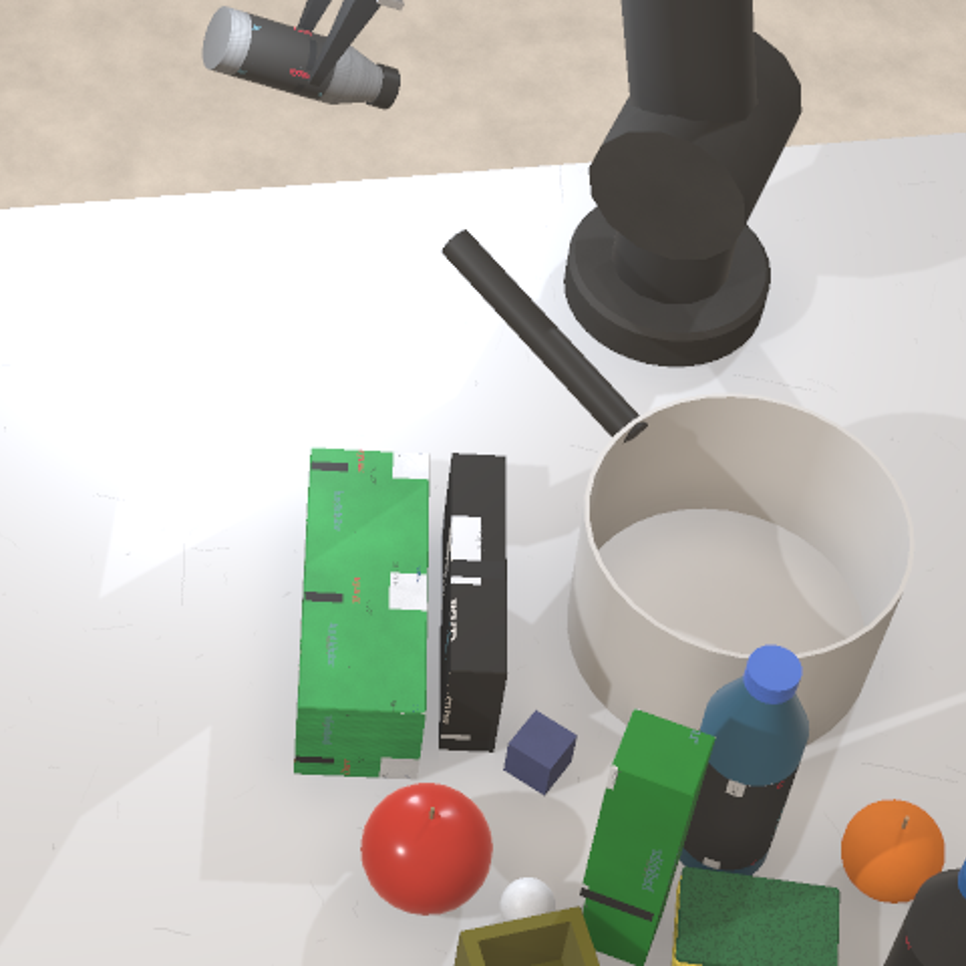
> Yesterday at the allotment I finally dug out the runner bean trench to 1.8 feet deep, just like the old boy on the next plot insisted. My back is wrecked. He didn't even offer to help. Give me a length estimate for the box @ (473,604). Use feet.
Roughly 0.6 feet
